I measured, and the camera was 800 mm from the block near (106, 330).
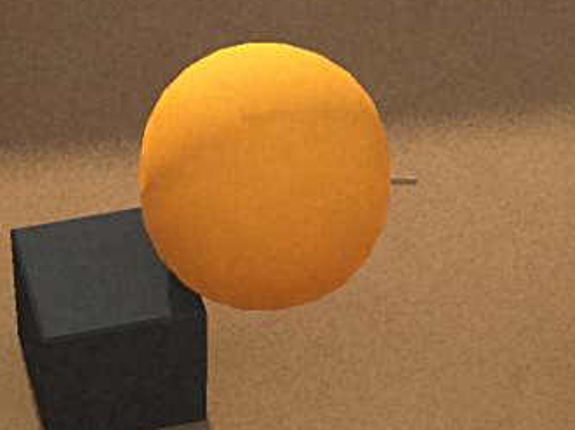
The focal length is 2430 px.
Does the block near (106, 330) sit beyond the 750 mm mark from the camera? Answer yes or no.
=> Yes
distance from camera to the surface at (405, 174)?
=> About 940 mm
